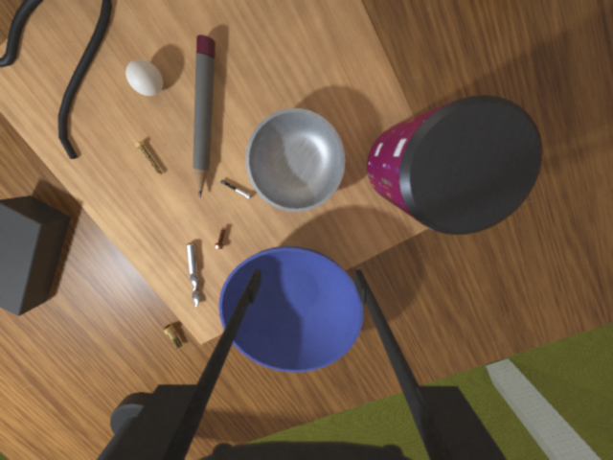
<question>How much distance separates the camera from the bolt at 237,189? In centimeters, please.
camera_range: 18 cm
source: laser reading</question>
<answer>18 cm</answer>
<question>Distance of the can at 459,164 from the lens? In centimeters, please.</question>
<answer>9.4 cm</answer>
